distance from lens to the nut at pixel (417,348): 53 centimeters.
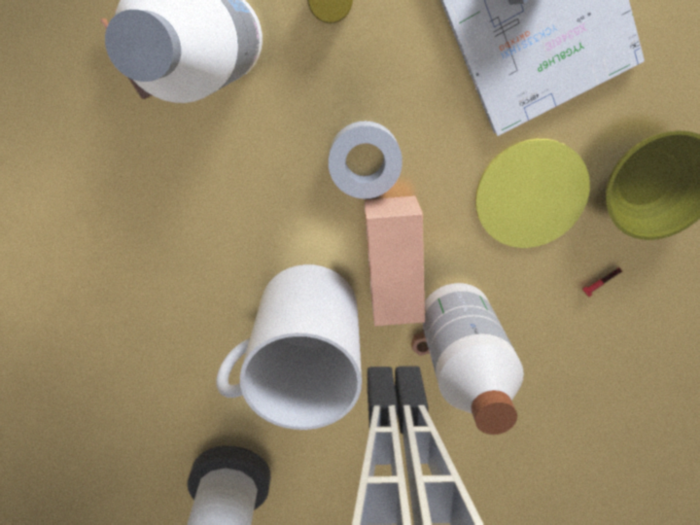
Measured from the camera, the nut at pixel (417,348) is 53 centimeters away.
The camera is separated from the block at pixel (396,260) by 44 centimeters.
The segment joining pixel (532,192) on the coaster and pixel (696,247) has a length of 18.2 centimeters.
